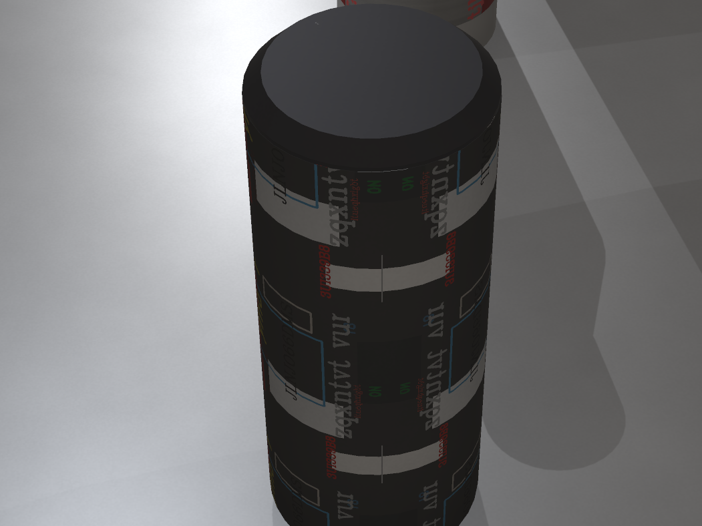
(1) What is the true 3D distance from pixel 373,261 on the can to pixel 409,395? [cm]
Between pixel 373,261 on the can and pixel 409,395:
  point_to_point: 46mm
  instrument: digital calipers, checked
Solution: The straight-line distance between pixel 373,261 on the can and pixel 409,395 is 4.6 centimetres.
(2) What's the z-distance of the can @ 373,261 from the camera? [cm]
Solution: The camera is separated from the can @ 373,261 by 36.9 centimetres.
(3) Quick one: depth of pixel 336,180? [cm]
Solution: In camera coordinates, pixel 336,180 has a depth of 35.4 centimetres.
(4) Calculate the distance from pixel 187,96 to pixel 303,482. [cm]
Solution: The 3D distance between pixel 187,96 and pixel 303,482 comes to 20.4 centimetres.
